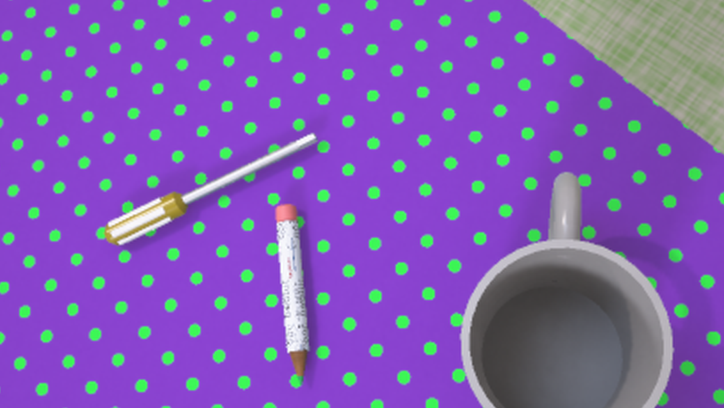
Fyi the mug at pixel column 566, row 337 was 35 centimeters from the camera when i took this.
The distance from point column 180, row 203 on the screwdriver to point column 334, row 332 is 10 centimeters.
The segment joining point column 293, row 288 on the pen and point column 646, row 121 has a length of 20 centimeters.
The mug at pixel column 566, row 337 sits 35 centimeters from the camera.
